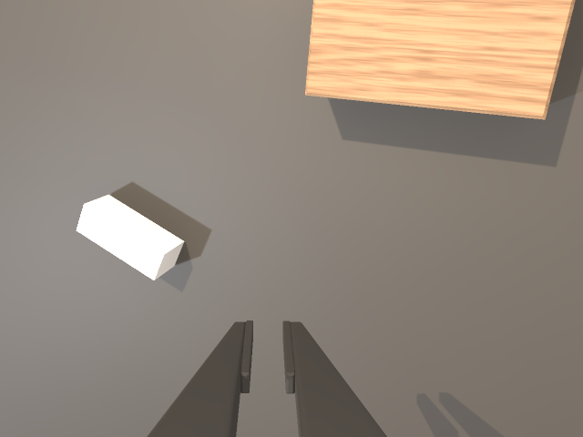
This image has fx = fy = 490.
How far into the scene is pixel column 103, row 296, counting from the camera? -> 321 mm.
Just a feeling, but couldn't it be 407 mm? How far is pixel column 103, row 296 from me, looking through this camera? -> 321 mm.
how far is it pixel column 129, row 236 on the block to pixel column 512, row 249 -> 197 mm.
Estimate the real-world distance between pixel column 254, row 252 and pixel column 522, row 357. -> 147 mm.
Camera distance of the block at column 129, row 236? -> 269 mm.
